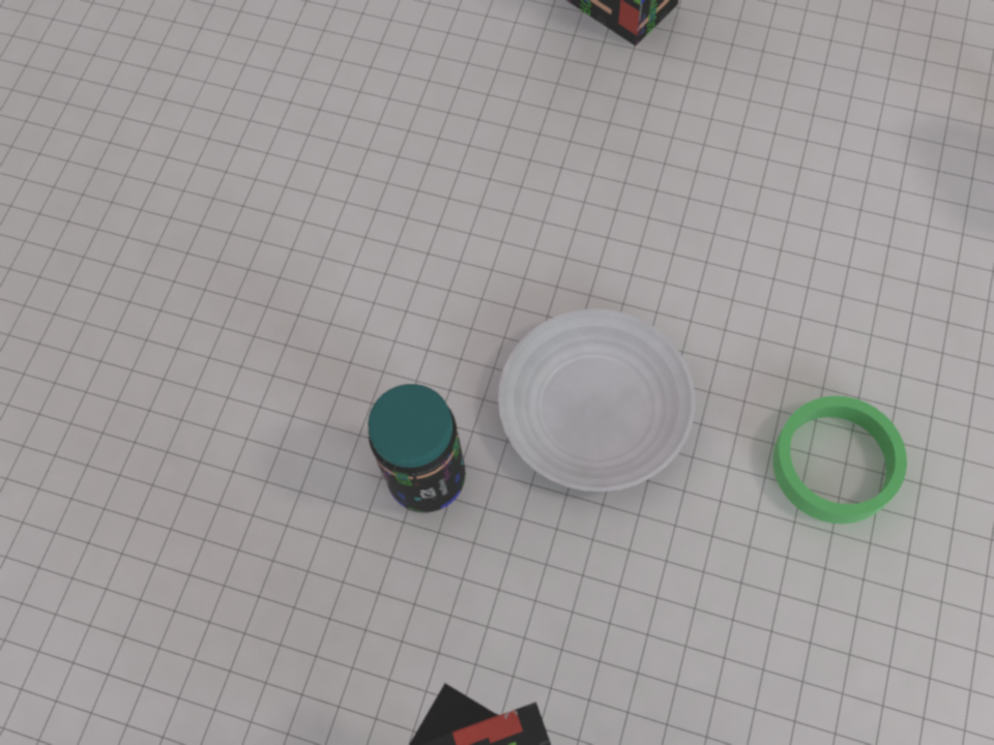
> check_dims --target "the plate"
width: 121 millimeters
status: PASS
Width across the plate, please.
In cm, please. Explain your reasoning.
Physical size = 12.1 cm, as given
Answer: 12.1 cm
